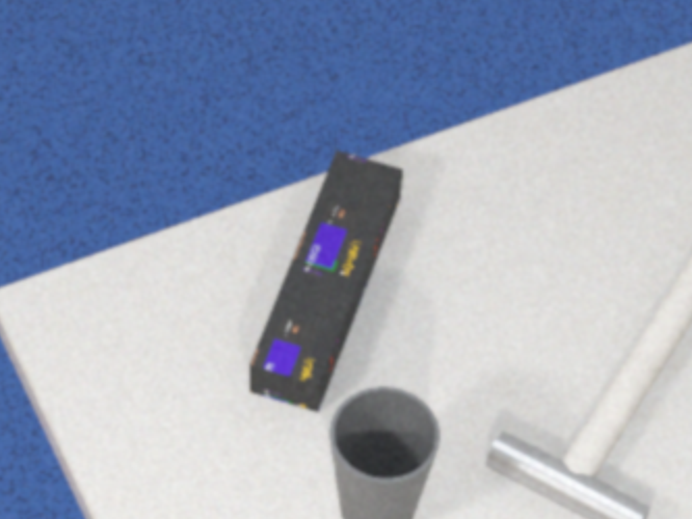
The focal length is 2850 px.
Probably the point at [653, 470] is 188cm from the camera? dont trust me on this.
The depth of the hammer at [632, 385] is 190cm.
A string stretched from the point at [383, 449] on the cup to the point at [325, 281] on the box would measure 13cm.
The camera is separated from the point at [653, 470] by 190cm.
